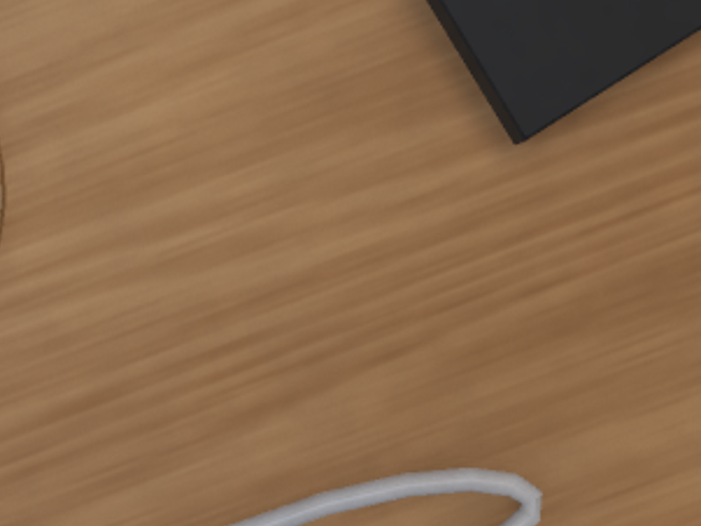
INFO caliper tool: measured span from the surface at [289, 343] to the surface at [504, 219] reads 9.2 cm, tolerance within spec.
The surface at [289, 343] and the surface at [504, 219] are 9.2 cm apart.
